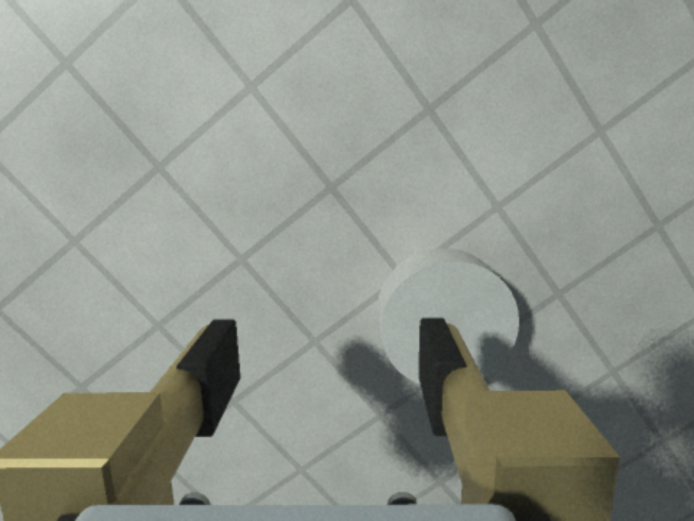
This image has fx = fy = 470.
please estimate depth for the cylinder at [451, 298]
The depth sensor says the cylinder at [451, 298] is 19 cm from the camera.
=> You said it's 19 cm.
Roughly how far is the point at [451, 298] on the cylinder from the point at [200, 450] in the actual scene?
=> 14.7 cm
